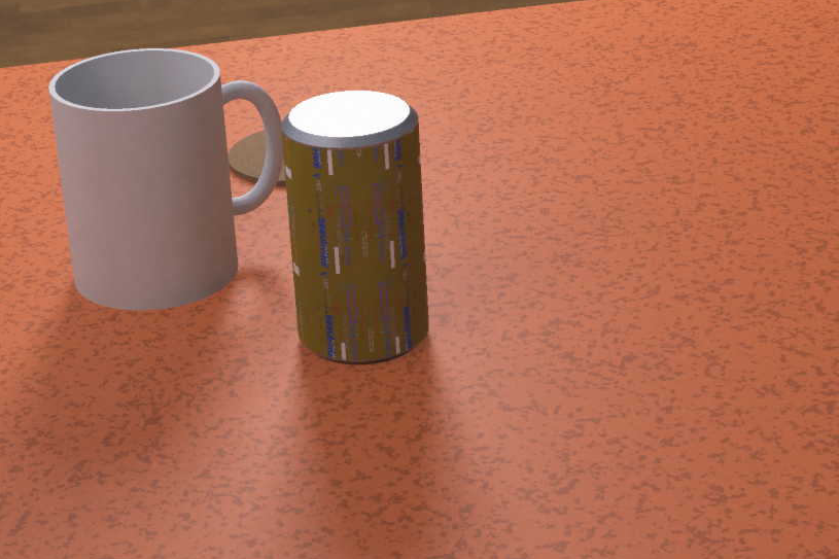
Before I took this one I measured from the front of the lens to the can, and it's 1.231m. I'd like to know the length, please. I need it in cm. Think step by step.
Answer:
Distance = 123.1 cm (as stated)
Edge pixels: (348, 91), (362, 363)
Span in pixels = √((362 − 348)² + (363 − 91)²) = 272 px
Focal length ≈ 2060 px
Physical span = distance × span in pixels ÷ focal length = 123.1 × 272 ÷ 2060 = 16.3 cm
